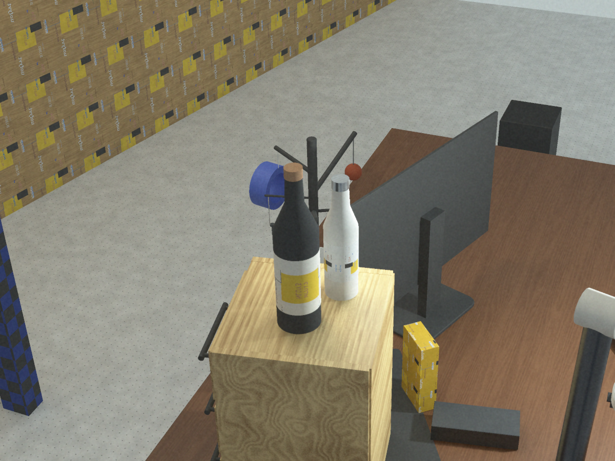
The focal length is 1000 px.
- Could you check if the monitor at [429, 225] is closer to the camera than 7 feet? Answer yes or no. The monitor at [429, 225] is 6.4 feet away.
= Yes
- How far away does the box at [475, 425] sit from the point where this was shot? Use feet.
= 5.8
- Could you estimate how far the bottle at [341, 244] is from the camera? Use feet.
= 4.9
